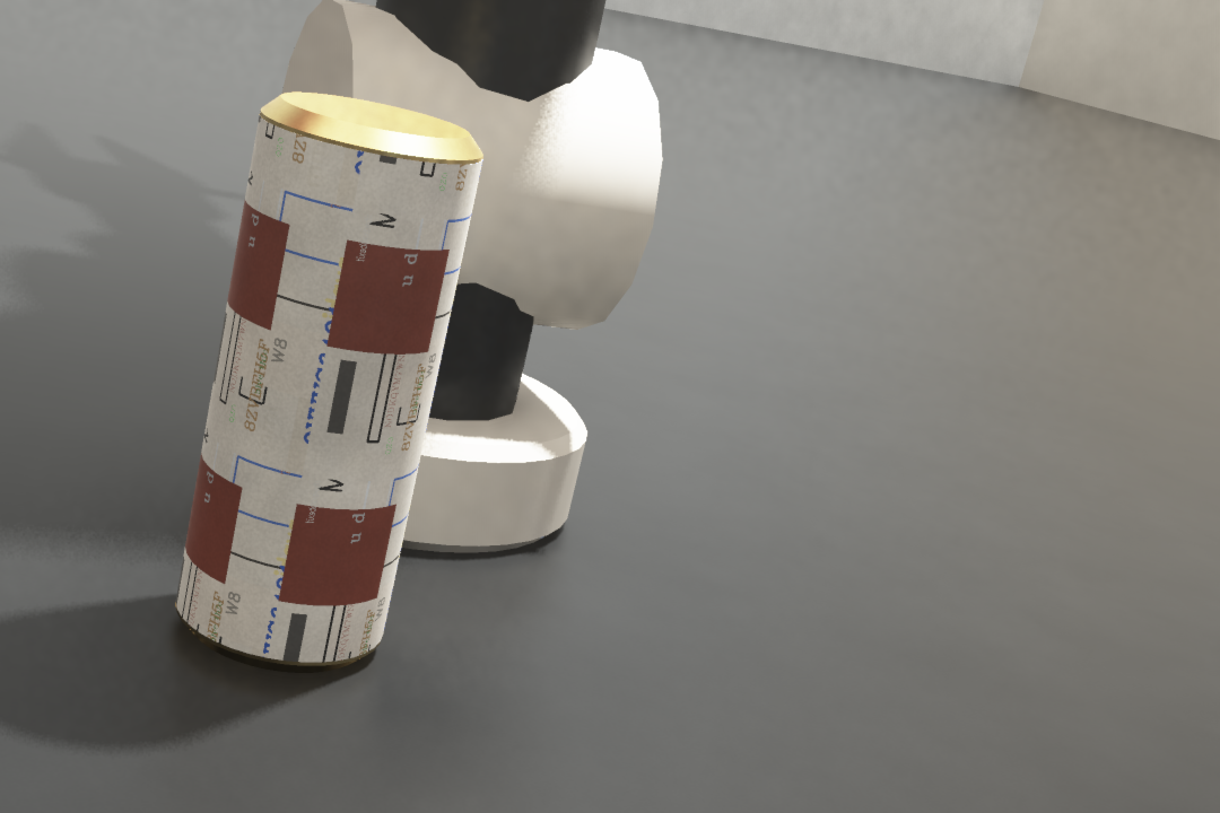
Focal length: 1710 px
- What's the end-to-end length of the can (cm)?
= 13.7
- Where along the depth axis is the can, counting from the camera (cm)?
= 39.1
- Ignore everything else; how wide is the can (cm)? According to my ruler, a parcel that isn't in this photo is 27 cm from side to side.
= 5.1
